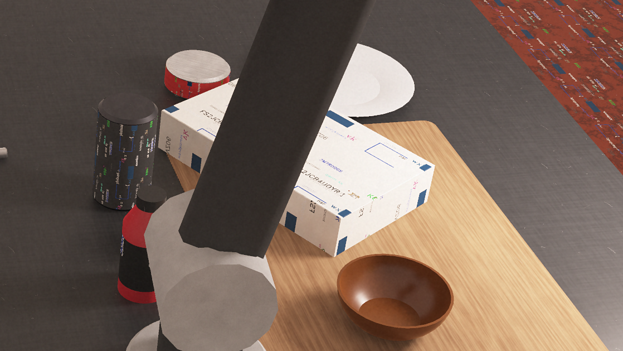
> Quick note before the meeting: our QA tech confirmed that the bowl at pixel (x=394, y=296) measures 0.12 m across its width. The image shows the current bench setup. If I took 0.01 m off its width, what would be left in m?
0.11 m
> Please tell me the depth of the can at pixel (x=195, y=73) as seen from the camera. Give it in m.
1.72 m
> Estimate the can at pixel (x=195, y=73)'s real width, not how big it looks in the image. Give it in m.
0.08 m
